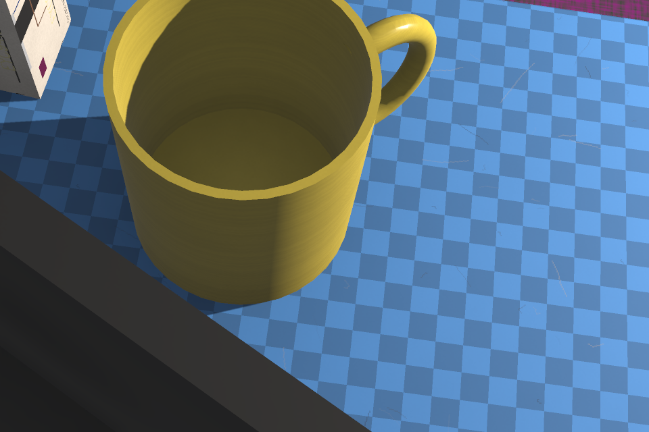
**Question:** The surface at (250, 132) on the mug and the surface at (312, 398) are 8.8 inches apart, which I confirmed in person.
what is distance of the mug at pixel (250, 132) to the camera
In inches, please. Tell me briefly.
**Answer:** 16 inches.

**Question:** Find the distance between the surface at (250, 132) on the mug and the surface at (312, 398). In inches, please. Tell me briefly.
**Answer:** Straight line: 8.8 inches.

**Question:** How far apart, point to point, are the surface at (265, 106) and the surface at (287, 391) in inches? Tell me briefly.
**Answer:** I get 8.9 inches.

